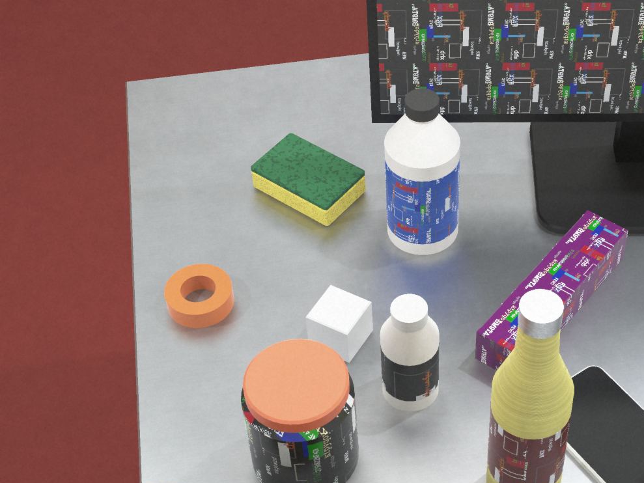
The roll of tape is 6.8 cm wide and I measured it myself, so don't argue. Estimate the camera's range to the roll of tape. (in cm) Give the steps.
Actual span = 6.8 cm (as stated)
Opposite edges: (167, 304), (232, 287)
Span in pixels = √((232 - 167)² + (304 - 287)²) = 67 px
Focal length ≈ 1270 px
Depth = focal length × actual span / span in pixels = 1270 × 6.8 / 67 = 128.9 cm
